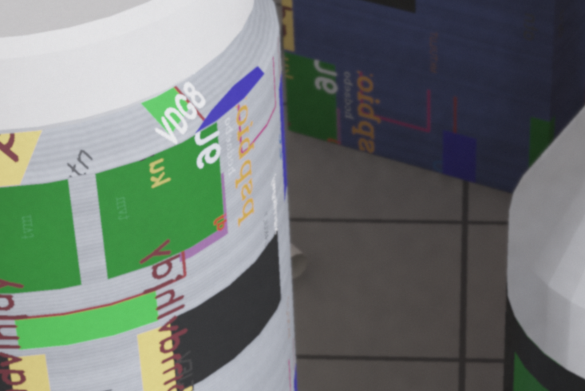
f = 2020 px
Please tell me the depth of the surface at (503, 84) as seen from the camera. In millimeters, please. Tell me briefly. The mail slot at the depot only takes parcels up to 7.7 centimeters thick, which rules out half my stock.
Close to 475 mm.

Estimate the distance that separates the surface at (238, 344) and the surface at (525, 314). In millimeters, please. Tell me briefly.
47 mm

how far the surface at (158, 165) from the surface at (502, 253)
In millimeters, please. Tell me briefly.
My estimate is 205 mm.

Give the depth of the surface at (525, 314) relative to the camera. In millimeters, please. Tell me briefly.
Looks like 321 mm.

